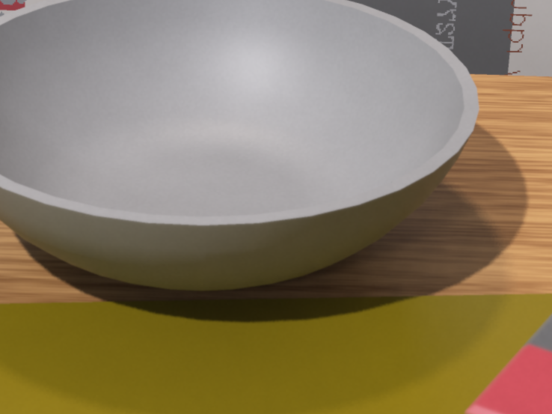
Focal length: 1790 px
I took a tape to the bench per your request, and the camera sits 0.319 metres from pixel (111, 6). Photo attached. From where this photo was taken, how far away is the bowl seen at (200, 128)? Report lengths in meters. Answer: 0.318
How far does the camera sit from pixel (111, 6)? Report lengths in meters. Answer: 0.319
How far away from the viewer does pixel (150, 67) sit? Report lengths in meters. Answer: 0.321
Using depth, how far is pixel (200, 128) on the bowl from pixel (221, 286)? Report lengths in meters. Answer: 0.058
